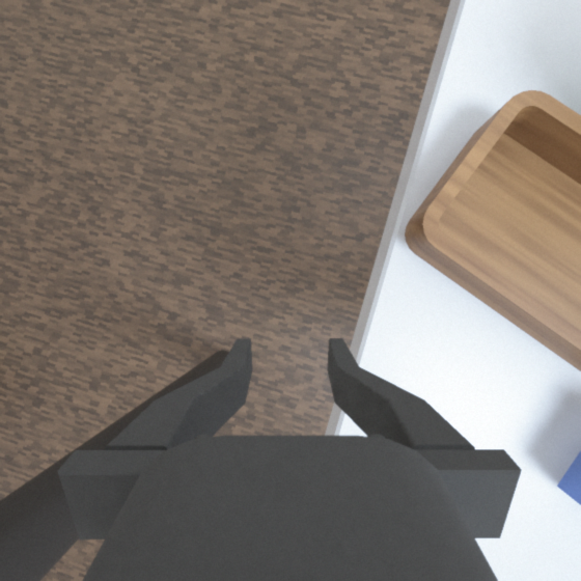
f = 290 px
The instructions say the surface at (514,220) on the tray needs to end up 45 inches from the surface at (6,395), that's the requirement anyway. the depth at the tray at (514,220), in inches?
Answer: 5.7 inches
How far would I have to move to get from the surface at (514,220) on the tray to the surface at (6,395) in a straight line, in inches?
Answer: 60.4 inches
